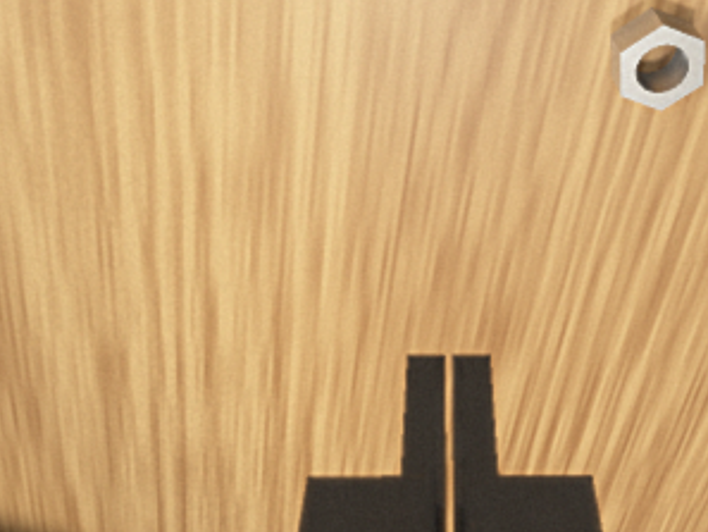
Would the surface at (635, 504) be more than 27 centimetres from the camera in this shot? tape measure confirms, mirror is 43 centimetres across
yep
